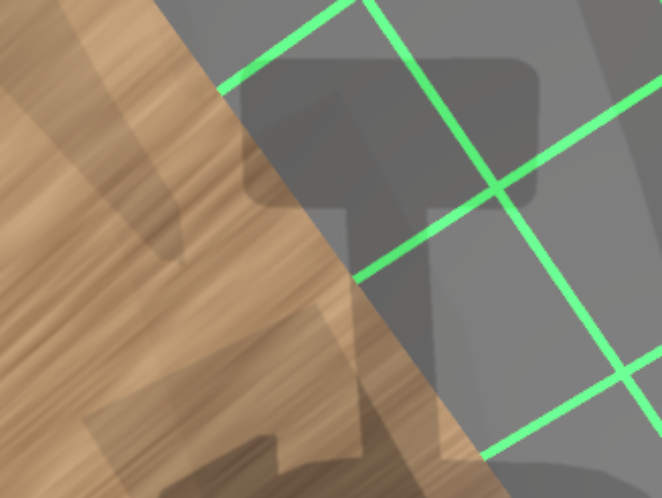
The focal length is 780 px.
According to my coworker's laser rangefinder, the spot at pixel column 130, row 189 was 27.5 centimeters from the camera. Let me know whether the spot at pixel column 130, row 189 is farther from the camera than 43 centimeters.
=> no
